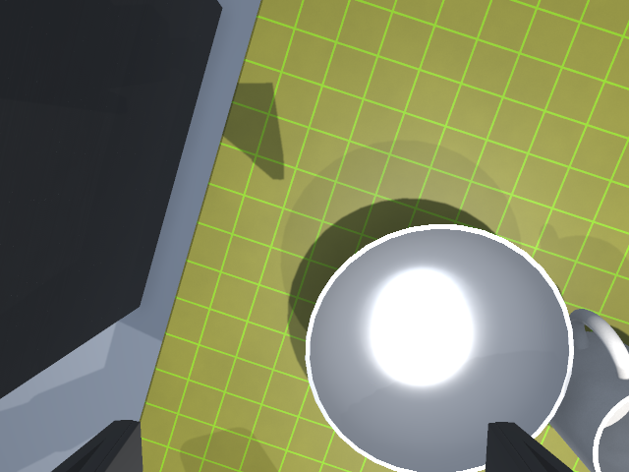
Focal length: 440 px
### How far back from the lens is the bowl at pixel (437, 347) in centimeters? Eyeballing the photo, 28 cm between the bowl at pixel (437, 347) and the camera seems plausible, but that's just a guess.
35.2 cm

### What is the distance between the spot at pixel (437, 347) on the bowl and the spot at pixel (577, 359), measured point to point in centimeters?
9.7 cm

